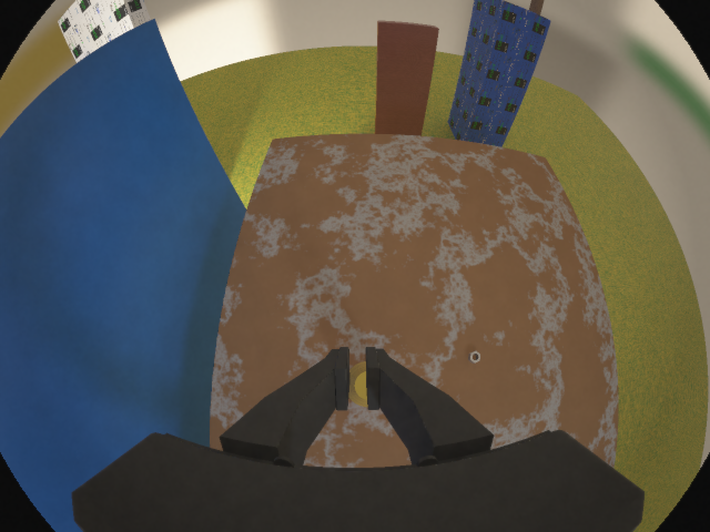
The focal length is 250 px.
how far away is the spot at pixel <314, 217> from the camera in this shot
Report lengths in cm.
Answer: 52 centimetres
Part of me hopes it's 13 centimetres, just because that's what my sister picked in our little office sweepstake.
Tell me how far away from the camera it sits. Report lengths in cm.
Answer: 52 centimetres
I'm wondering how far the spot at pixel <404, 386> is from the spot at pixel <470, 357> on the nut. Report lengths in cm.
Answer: 35 centimetres
